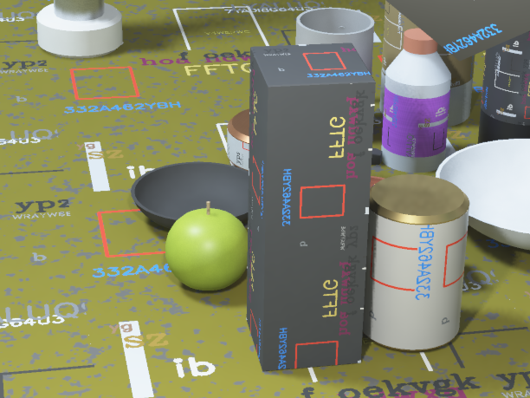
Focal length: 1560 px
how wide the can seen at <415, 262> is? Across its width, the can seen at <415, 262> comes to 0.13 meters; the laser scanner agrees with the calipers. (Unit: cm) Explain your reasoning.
Real size = 13.0 cm (from the question)
There's nothing to calculate: the width is 13.0 cm.
